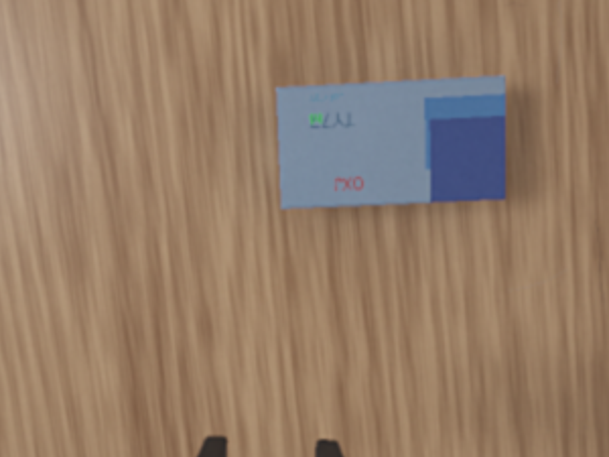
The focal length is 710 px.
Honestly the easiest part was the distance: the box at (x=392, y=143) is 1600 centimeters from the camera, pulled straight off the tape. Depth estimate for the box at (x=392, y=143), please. I think there's been a mix-up: it looks like 24.2 centimeters, not 1600 centimeters.
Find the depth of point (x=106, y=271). 27.3 centimeters
